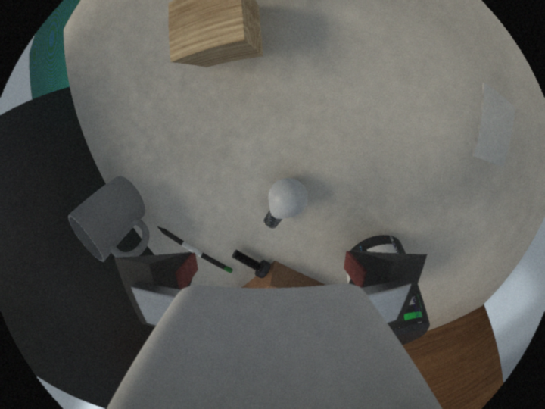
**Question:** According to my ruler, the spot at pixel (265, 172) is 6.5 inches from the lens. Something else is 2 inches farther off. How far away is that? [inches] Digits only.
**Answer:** 8.5

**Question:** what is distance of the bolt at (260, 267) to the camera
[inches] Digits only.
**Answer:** 8.8

